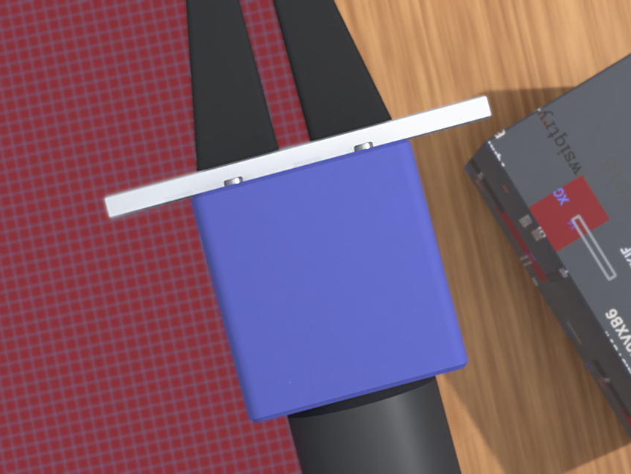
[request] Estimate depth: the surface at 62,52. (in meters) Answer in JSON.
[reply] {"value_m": 1.584}
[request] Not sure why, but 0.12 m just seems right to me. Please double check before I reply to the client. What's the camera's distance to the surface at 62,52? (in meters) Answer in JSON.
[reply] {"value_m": 1.584}
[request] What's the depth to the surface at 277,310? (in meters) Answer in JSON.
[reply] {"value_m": 0.402}
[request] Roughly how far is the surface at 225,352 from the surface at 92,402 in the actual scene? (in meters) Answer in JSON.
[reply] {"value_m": 0.137}
